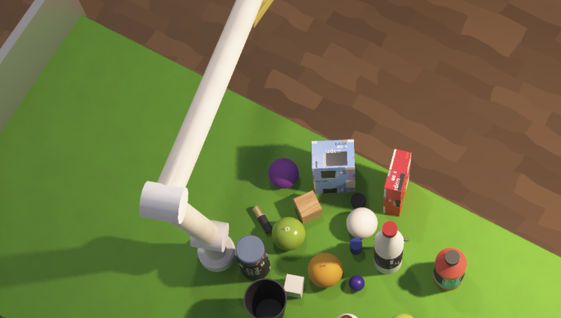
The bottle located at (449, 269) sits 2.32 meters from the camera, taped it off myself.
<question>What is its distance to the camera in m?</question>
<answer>2.32 meters.</answer>
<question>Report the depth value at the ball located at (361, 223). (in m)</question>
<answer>2.42 meters.</answer>
